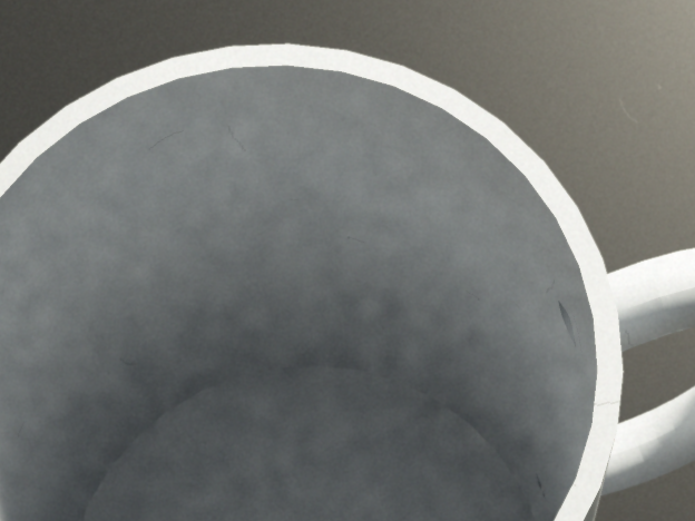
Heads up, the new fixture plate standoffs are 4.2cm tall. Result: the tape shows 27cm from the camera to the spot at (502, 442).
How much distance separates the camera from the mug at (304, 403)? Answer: About 27.9cm
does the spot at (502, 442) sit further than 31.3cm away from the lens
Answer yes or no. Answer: No
